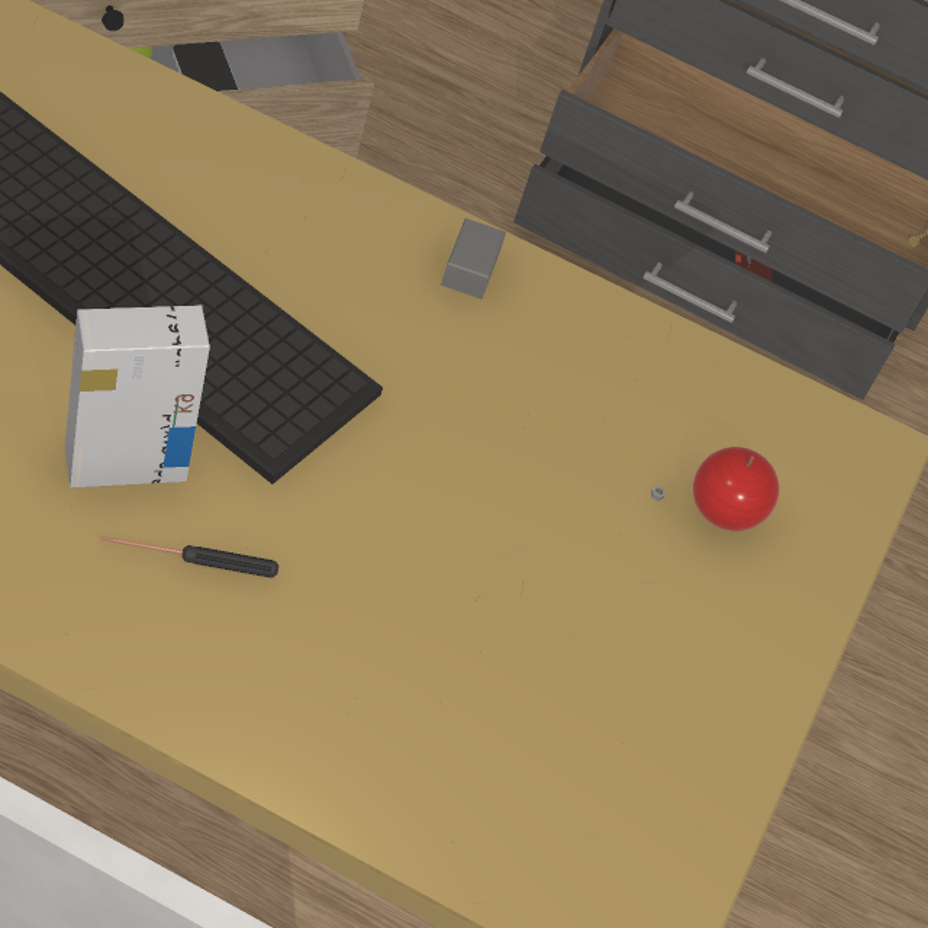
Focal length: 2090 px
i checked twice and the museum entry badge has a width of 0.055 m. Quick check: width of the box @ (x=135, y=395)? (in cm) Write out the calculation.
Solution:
Distance from the camera ≈ 148.7 cm
Edge pixels: (69, 390), (199, 402)
Size in pixels = sqrt((199 - 69)^2 + (402 - 390)^2) = 131 px
Physical size = distance from the camera * size in pixels / focal length = 148.7 * 131 / 2090 = 9.3 cm
